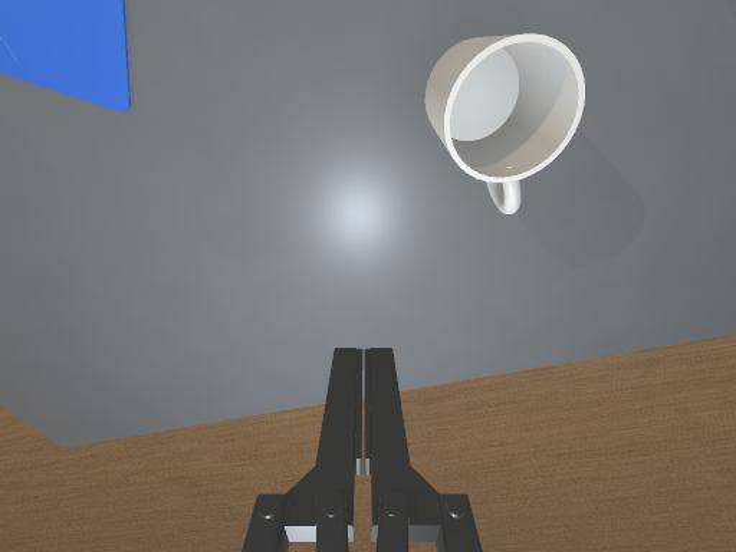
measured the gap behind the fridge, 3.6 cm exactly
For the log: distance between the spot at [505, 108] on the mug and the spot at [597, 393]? 173.9 cm
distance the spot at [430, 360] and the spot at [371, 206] 20.3 cm
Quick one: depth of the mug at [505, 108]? 25 cm
